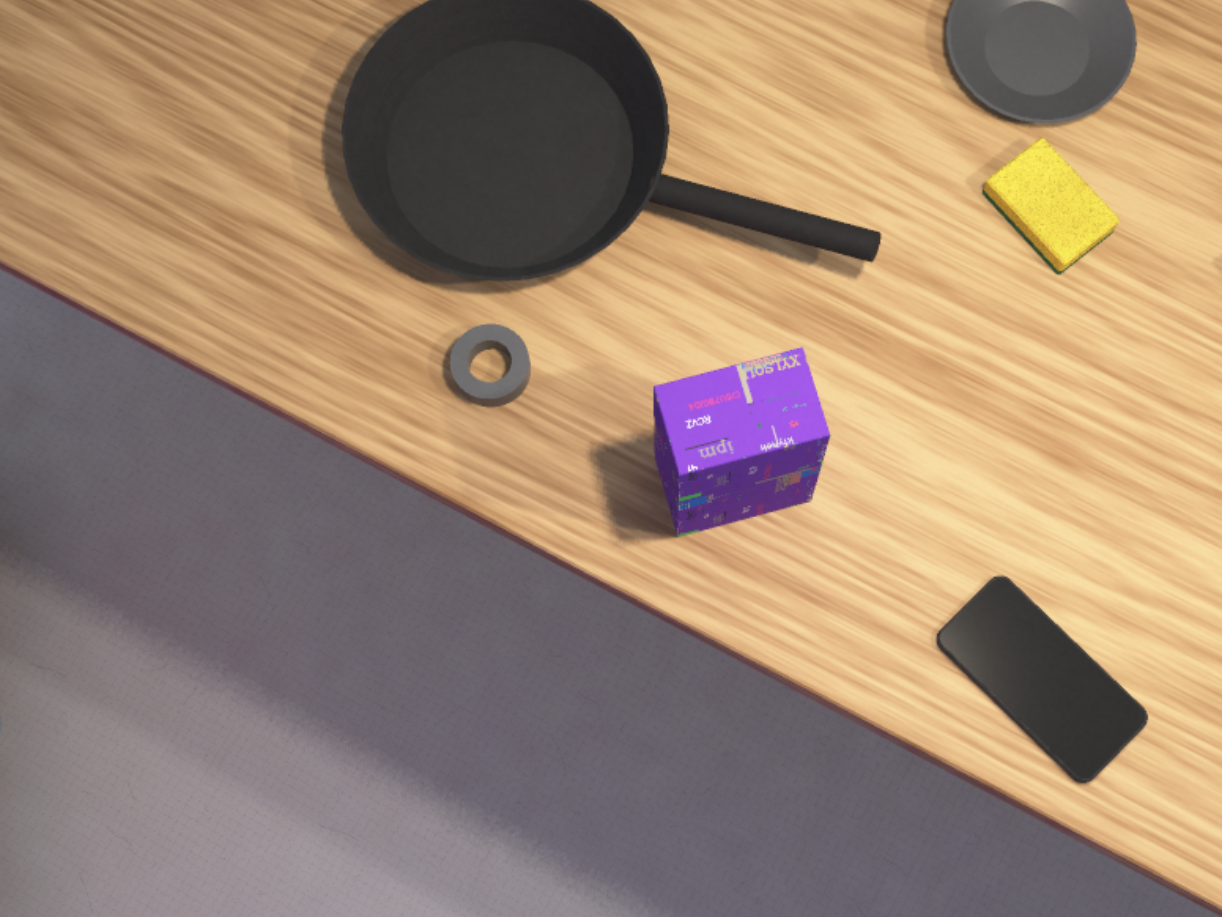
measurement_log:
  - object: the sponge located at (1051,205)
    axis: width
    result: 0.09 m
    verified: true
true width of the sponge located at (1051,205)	0.09 m
